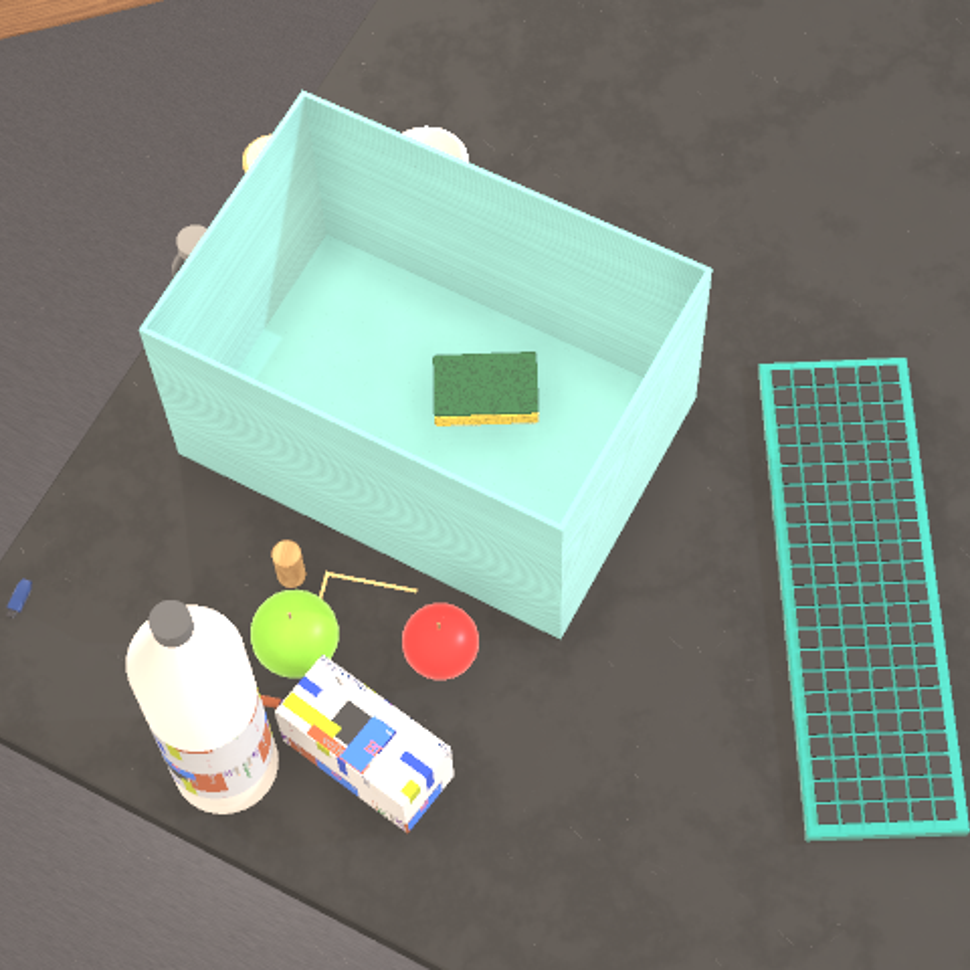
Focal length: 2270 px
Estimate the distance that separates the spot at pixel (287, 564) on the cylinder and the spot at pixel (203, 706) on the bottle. 0.28 m or so.
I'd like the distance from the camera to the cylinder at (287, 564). Roughly 1.9 m.
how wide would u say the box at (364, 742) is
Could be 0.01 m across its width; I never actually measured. About 0.08 m.
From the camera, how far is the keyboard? About 1.9 m from the camera.
